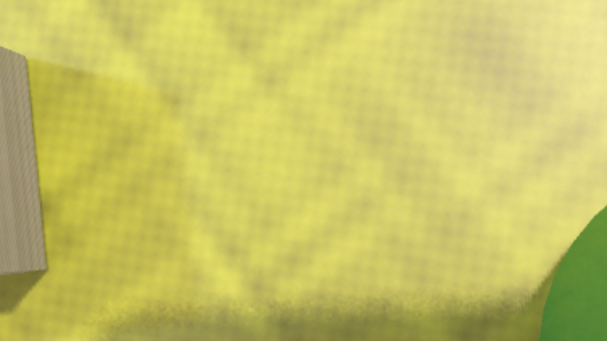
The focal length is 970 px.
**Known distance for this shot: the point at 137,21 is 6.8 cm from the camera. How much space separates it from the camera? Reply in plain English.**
6.8 cm.

